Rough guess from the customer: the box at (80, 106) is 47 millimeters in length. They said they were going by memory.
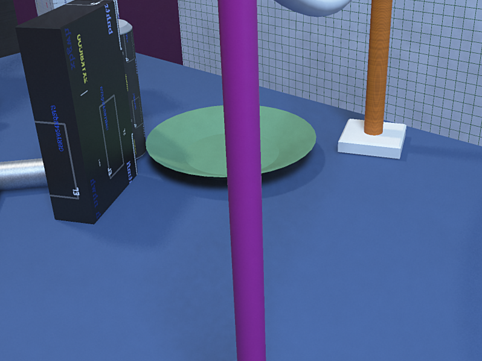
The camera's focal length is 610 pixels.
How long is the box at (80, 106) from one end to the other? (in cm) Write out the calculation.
Distance from the camera ≈ 49.3 cm
Opposite edges: (64, 4), (92, 224)
Apparent size = √((92 - 64)² + (224 - 4)²) = 222 px
Actual size = distance from the camera × apparent size / focal length = 49.3 × 222 / 610 = 17.9 cm
